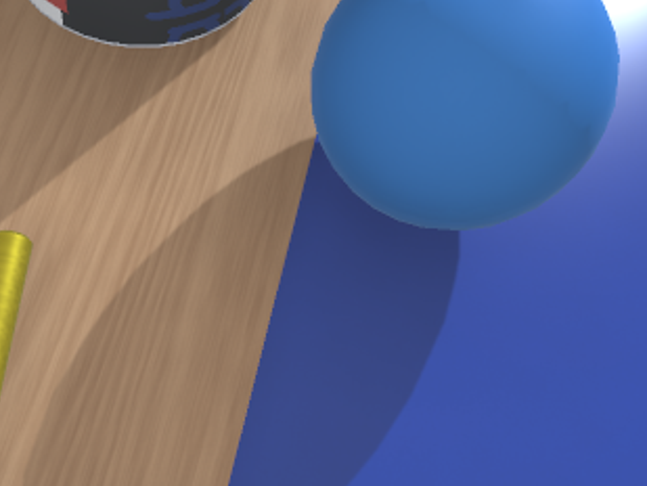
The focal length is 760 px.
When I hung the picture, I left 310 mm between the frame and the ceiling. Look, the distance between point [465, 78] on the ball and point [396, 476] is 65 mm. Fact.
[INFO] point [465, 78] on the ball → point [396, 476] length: 65 mm
